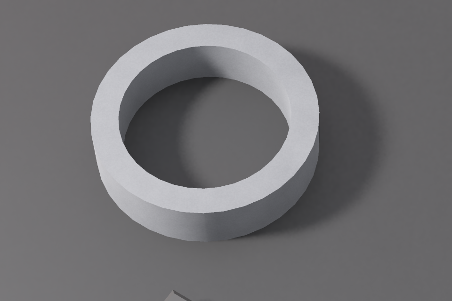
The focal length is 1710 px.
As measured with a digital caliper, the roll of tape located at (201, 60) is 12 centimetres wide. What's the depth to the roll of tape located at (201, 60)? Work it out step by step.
Real size = 12.0 cm, as given
Edges: (93, 143), (318, 122)
Size in pixels = √((318 - 93)² + (143 - 122)²) = 226 px
Depth = focal length · real size / size in pixels = 1710 · 12.0 / 226 = 90.8 cm
